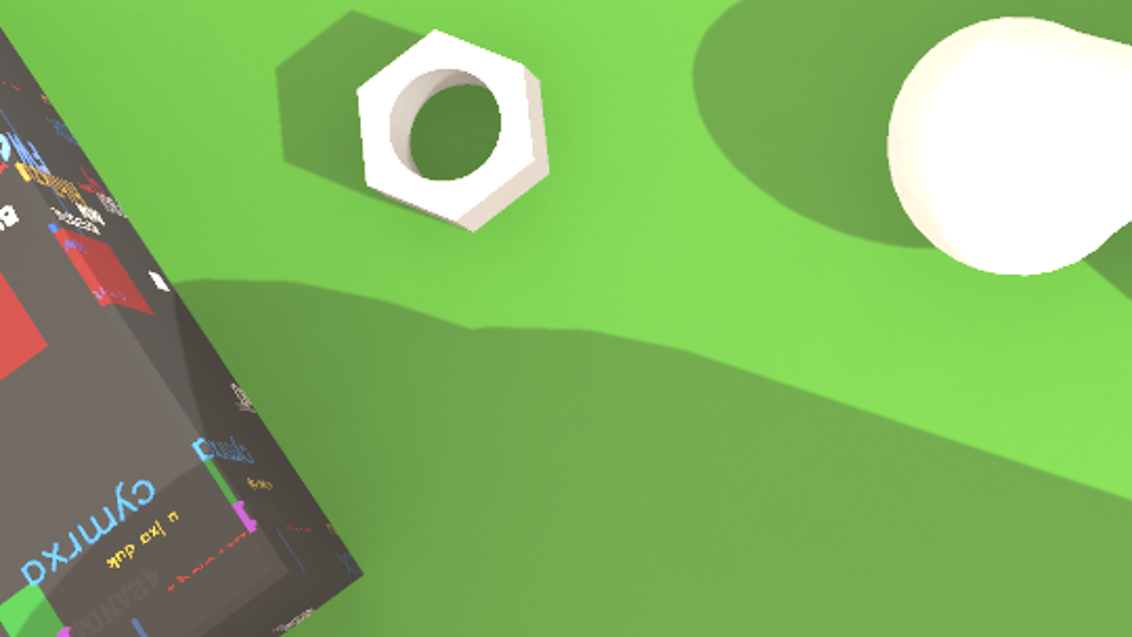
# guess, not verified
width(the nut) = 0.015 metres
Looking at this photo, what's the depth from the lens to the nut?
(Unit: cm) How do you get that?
Actual size ≈ 1.9 cm
Edge pixels: (360, 93), (548, 168)
Size in pixels = √((548 − 360)² + (168 − 93)²) = 202 px
Focal length ≈ 2820 px
Distance = focal length × actual size ÷ size in pixels = 2820 × 1.9 ÷ 202 = 26.5 cm
